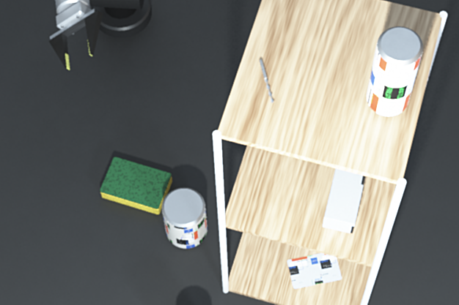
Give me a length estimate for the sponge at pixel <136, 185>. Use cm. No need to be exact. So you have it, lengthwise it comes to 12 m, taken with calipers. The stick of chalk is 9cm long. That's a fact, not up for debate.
That 12 m doesn't fit this picture. I'd estimate 12cm.
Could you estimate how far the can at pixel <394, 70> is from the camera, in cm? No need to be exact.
125cm
